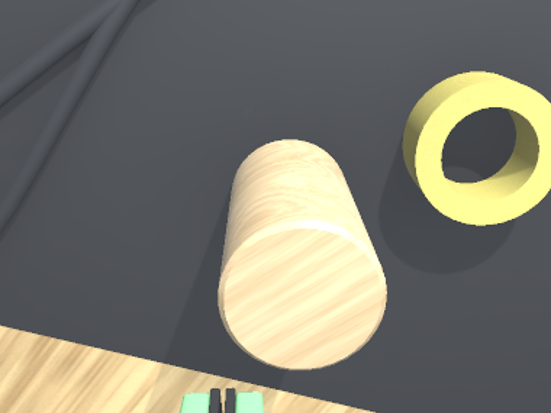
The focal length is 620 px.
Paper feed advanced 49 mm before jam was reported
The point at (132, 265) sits 231 mm from the camera.
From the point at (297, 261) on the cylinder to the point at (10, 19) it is 129 mm.
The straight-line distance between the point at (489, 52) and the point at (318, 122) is 62 mm.
